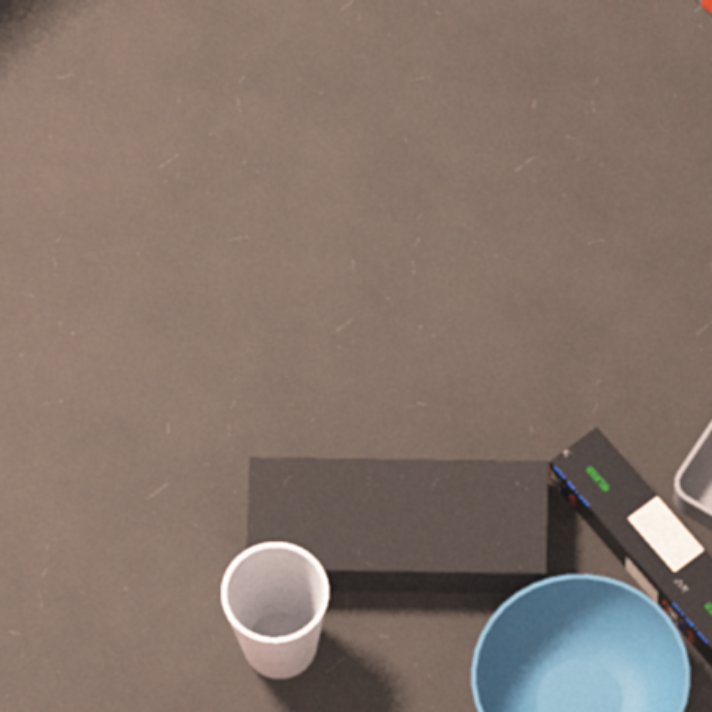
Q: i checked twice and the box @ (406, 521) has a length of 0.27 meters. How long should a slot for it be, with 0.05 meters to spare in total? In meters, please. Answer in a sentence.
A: It works out to 0.32 meters.
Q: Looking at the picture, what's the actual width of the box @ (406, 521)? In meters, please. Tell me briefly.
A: 0.12 meters wide.
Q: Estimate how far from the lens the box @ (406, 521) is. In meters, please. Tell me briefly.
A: Depth: 5.18 meters.
